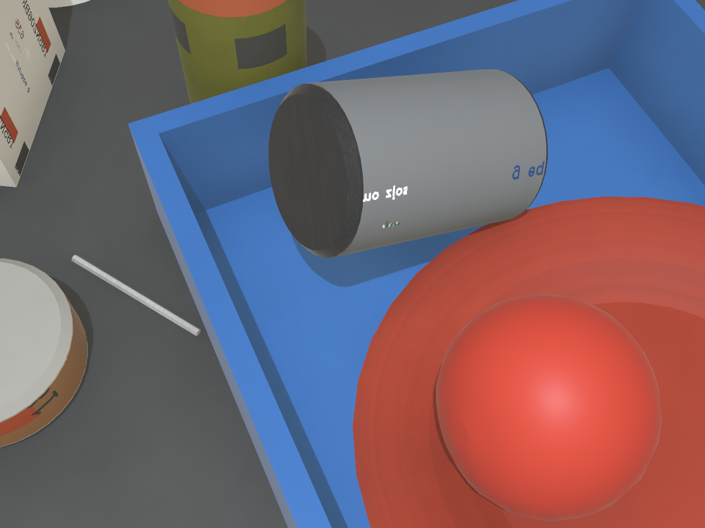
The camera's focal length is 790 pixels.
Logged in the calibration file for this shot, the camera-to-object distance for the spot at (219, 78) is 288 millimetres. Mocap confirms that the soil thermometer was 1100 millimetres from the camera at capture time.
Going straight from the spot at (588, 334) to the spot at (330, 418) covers 112 millimetres.
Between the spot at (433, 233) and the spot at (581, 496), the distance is 102 millimetres.
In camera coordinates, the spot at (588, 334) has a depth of 204 millimetres.
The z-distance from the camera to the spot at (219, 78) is 288 millimetres.
